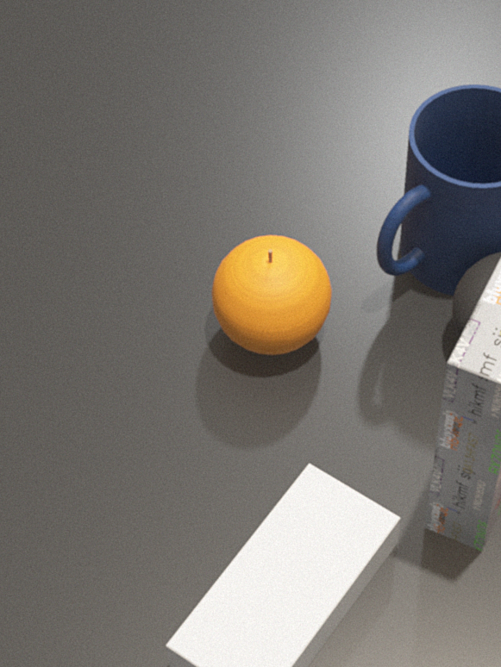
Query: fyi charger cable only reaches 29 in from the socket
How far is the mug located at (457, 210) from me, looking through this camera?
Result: Around 35.1 in
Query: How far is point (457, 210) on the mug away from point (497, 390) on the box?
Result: Around 7.7 in
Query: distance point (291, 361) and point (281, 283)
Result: Around 2.6 in
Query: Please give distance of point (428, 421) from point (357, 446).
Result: Around 1.8 in
